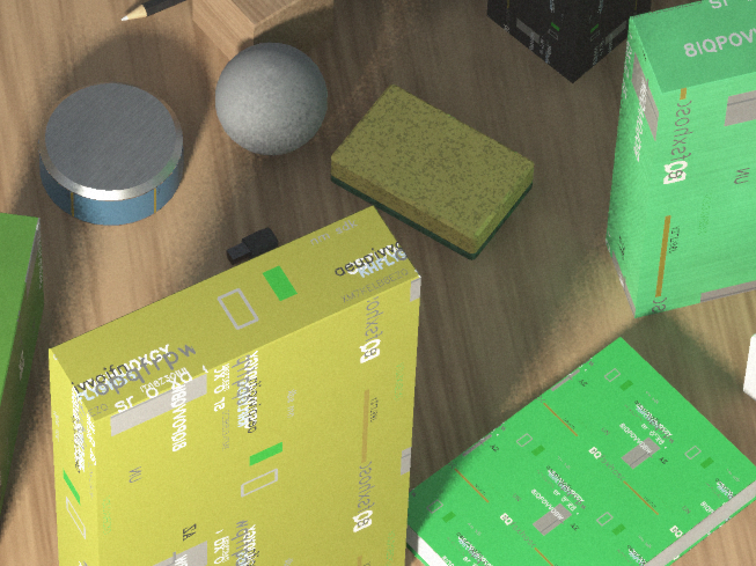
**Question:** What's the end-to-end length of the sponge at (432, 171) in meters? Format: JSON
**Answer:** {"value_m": 0.11}

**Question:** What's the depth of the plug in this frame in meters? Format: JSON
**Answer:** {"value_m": 3.1}

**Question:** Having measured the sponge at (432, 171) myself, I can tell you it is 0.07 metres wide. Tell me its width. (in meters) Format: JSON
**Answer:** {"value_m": 0.07}

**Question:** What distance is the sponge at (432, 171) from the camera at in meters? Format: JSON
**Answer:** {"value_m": 3.05}

